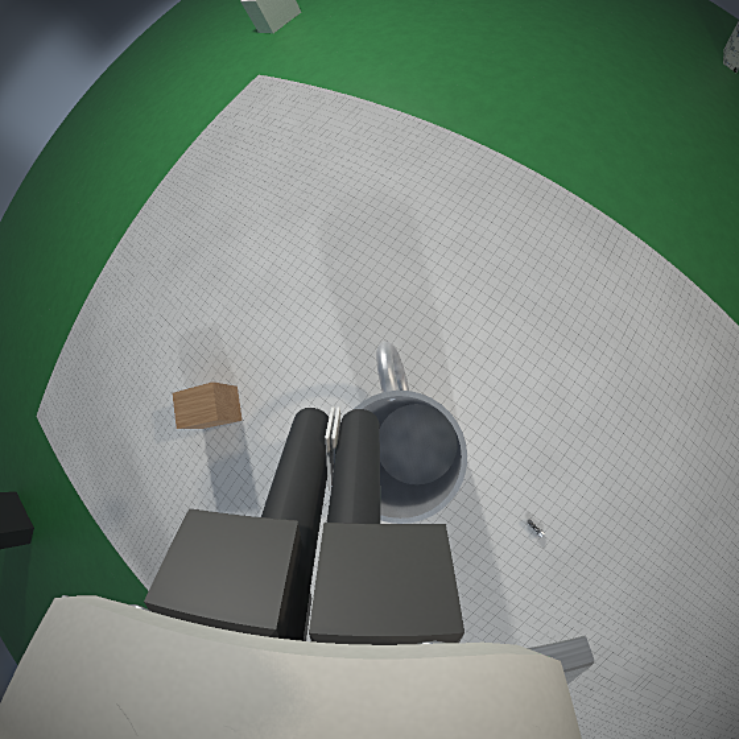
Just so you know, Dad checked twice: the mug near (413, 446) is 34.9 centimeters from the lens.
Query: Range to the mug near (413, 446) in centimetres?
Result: 34.9 cm
